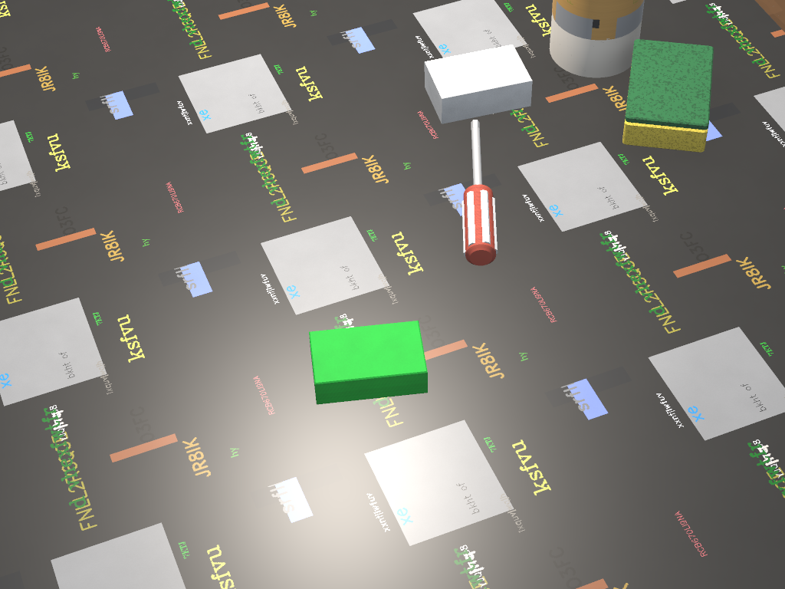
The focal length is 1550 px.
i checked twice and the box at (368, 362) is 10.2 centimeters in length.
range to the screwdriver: 154.2 centimeters
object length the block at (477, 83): 11.1 centimeters
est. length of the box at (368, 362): 10.2 centimeters
